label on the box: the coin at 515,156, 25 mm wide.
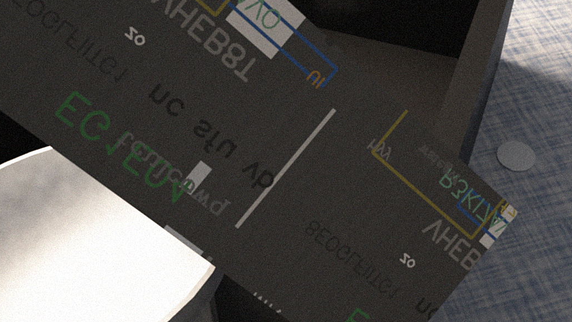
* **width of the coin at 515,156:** 25 mm.
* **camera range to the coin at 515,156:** 441 mm.
